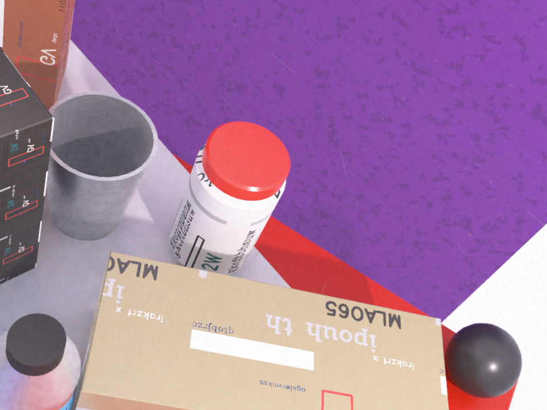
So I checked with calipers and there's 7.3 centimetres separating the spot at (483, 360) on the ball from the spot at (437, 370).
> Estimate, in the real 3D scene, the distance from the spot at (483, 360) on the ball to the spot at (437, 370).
7.3 centimetres.
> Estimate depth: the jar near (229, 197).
51.2 centimetres.
